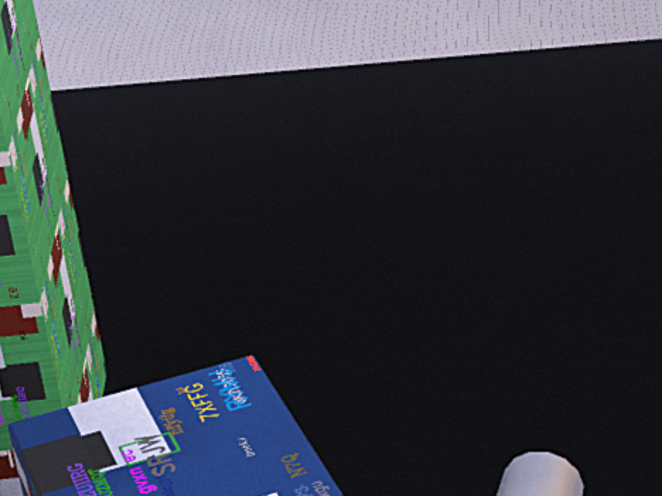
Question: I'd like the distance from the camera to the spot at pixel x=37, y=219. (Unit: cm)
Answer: Roughly 83 cm.

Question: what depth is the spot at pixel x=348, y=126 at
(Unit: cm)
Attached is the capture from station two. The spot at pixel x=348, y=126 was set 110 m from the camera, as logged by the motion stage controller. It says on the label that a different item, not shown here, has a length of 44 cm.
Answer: I think there's been a mix-up: it looks like 110 cm, not 110 m.

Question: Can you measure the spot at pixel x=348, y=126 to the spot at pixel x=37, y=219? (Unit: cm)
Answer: Roughly 29.3 cm.

